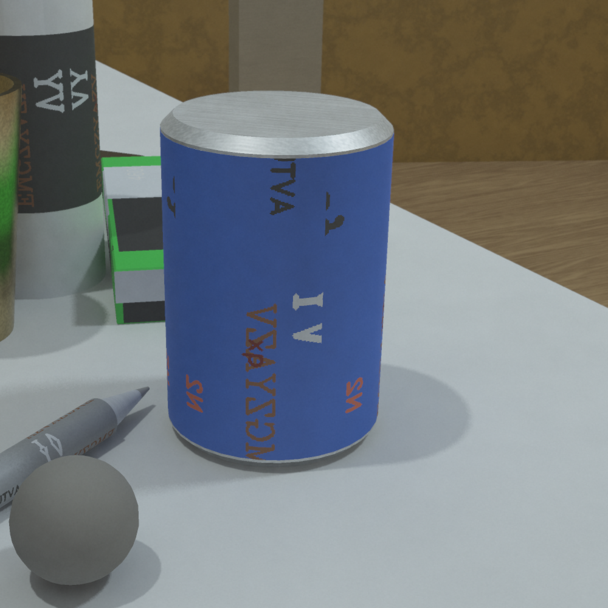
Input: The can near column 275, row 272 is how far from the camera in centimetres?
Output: 32.4 cm
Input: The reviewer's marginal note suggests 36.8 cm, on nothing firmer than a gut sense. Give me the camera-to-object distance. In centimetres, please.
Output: 32.4 cm
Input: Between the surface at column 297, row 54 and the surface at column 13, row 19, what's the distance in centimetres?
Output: 245.8 cm
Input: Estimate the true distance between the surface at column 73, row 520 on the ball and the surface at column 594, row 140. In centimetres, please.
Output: 377.1 cm
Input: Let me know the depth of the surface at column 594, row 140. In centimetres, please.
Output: 383.1 cm
